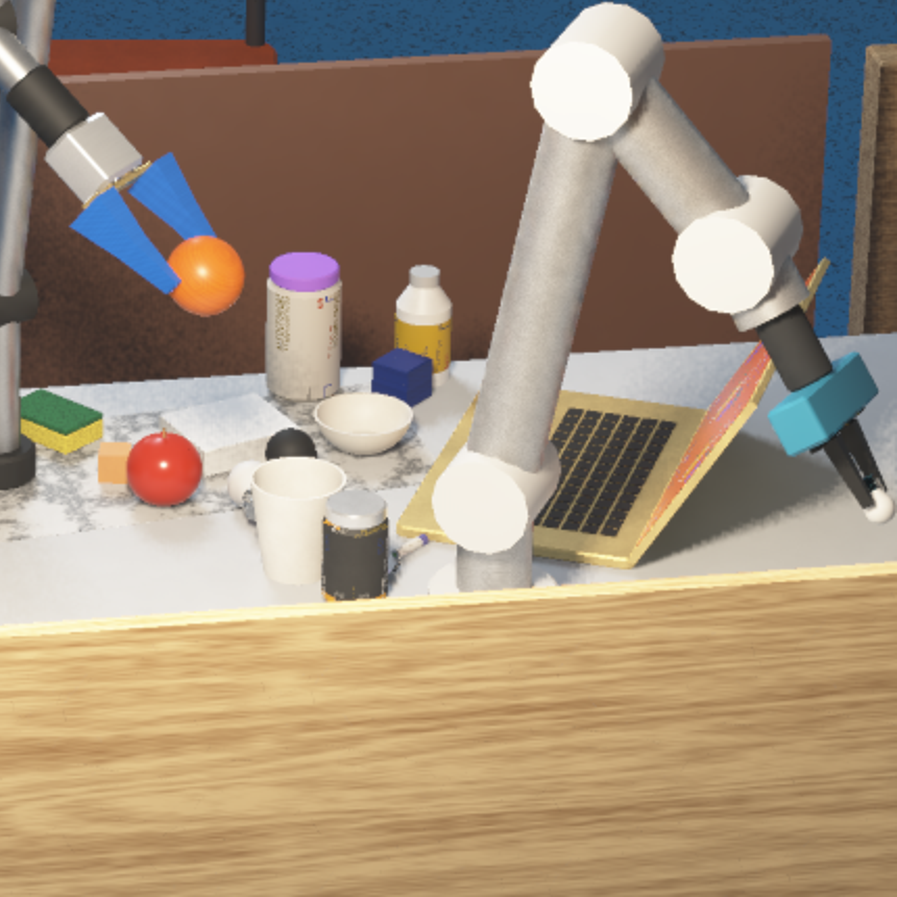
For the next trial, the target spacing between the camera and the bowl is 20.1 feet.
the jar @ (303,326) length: 0.5 feet
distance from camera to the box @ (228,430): 17.1 feet
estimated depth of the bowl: 17.3 feet
